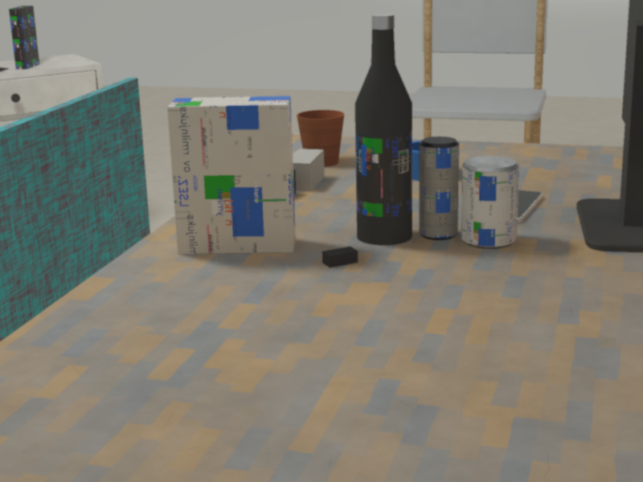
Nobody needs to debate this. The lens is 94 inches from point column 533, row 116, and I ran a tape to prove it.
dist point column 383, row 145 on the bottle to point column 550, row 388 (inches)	13.7
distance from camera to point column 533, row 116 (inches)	94
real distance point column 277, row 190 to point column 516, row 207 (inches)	9
